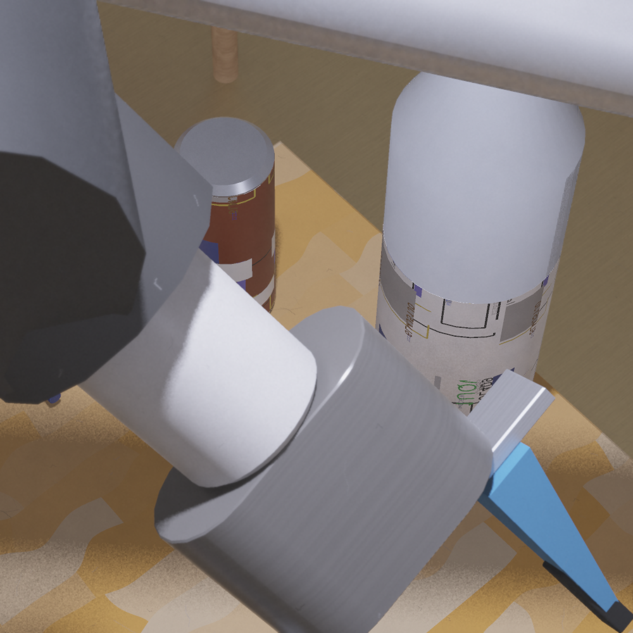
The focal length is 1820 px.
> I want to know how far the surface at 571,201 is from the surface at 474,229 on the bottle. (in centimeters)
approx 5.6cm
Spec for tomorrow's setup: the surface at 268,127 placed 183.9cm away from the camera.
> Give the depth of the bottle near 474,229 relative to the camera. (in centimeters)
81.5cm.
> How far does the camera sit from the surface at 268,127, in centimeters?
Depth: 196.8cm.
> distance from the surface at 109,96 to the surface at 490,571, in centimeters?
I get 56.9cm.
